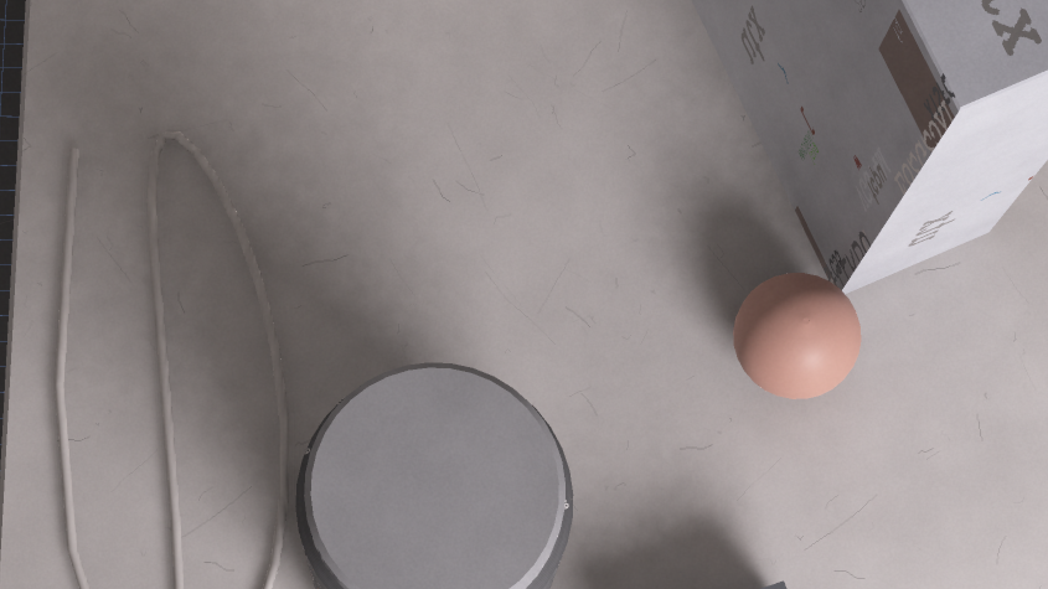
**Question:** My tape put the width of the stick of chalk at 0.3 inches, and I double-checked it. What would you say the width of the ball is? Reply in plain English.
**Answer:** About 1.6 inches across.

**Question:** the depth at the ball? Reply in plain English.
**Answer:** About 33.8 inches.

